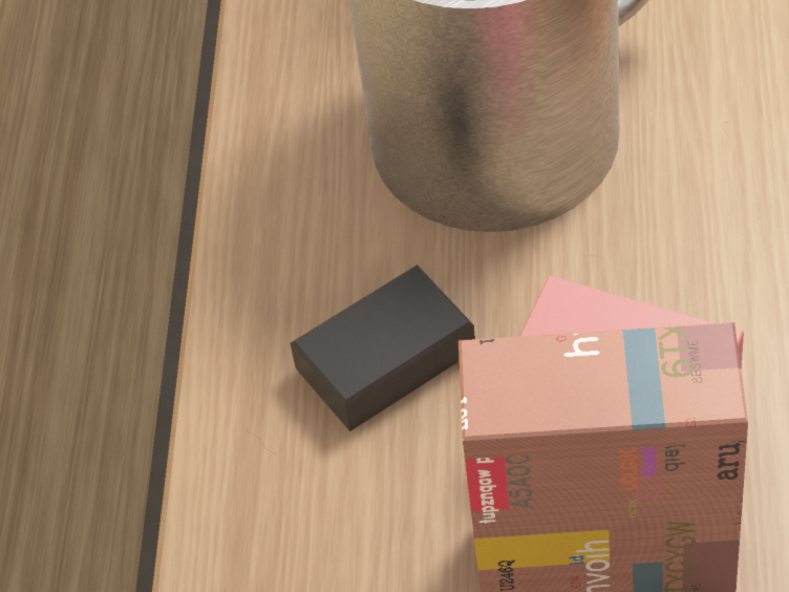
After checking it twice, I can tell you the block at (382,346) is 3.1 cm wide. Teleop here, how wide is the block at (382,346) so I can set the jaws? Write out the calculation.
Physical size ≈ 3.1 cm (from the question)
No estimate is needed, so the answer is 3.1 cm.
